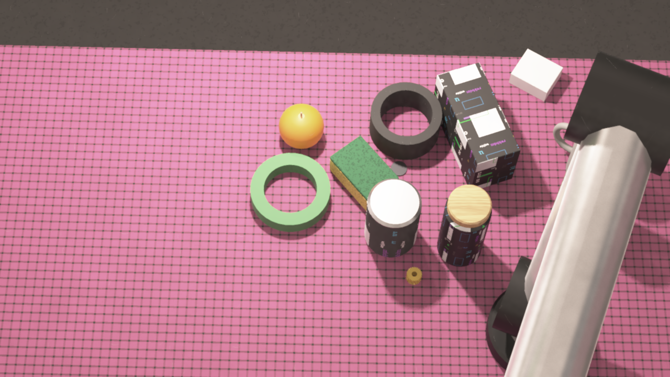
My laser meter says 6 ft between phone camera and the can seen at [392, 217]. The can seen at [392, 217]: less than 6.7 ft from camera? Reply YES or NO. YES
